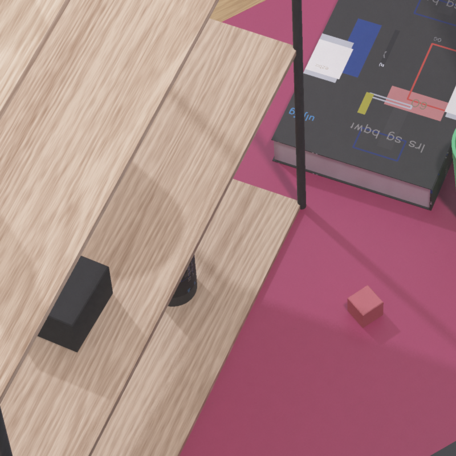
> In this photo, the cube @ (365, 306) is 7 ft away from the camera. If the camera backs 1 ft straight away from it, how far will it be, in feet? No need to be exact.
8 ft
